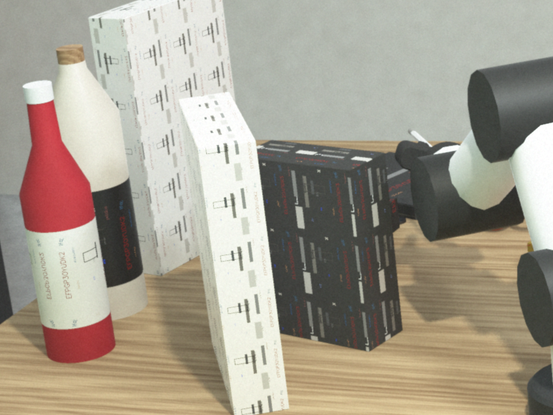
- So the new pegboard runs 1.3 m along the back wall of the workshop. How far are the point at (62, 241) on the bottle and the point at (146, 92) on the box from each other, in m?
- 0.28 m
